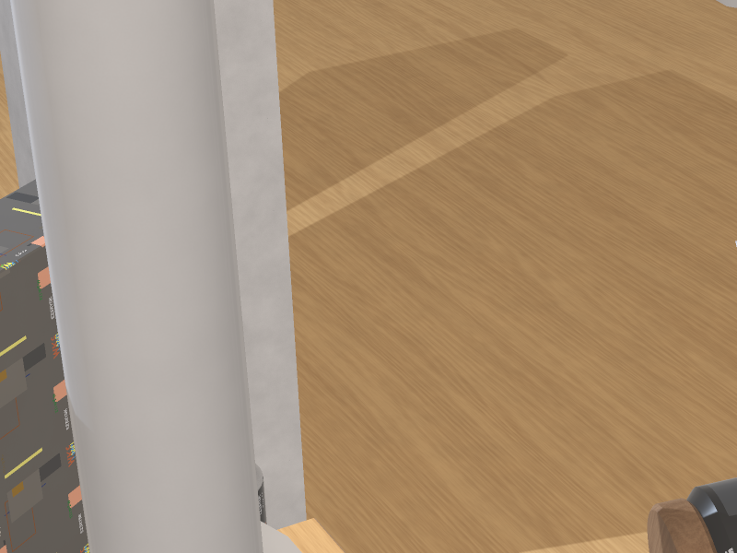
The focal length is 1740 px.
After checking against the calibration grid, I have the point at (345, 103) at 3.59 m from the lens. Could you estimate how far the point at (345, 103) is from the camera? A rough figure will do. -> 3.59 m
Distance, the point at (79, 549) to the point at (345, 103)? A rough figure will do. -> about 2.71 m
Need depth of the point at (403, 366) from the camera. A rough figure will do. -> about 2.61 m
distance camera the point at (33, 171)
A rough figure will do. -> about 2.42 m
